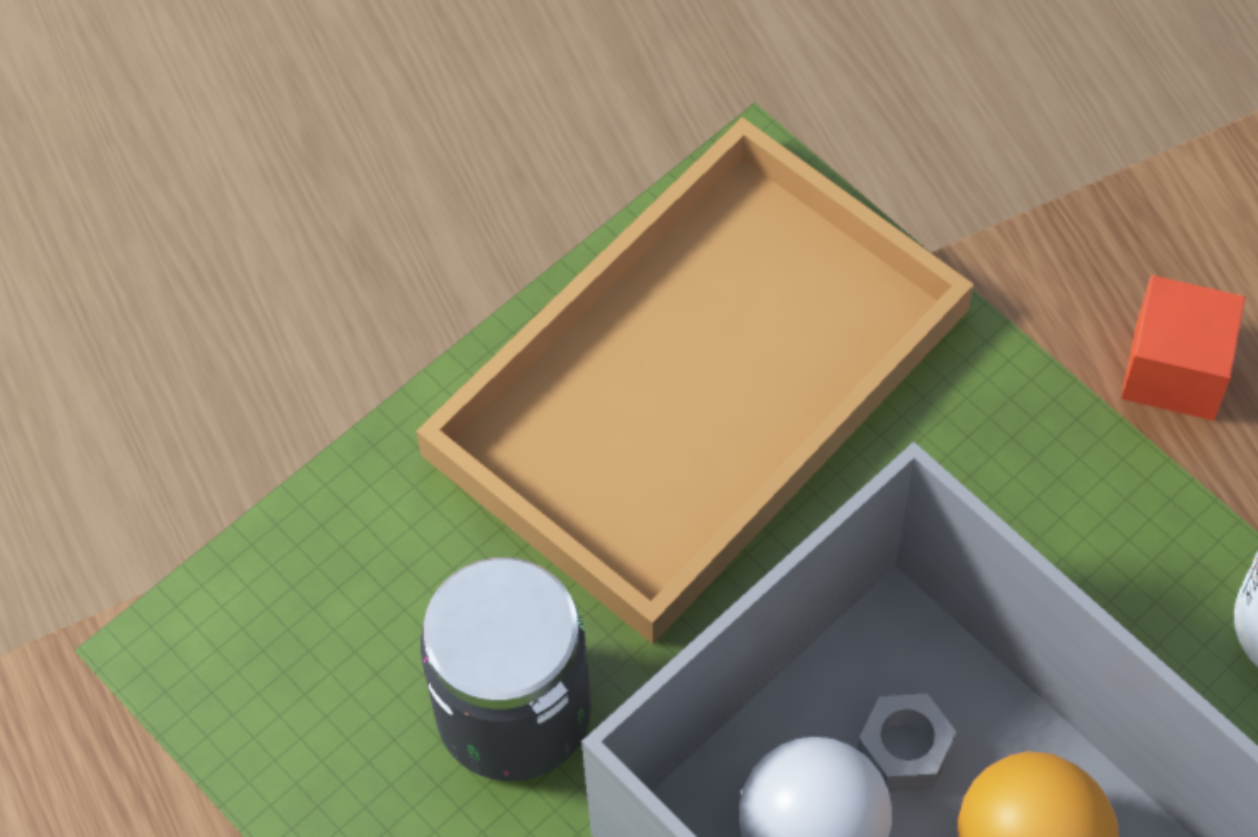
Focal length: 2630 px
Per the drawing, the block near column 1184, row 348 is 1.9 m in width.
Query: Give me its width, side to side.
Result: About 1.9 inches, going by the photo. Is 1.9 m a typo?
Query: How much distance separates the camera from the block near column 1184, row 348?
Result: 50 inches
